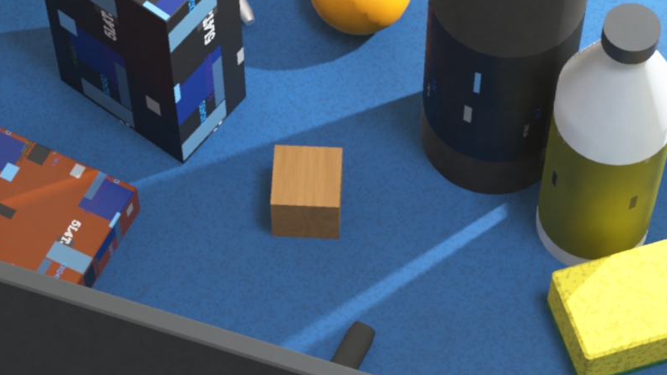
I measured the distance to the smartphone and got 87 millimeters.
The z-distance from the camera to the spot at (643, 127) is 1190 millimeters.
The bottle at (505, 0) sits 1167 millimeters from the camera.
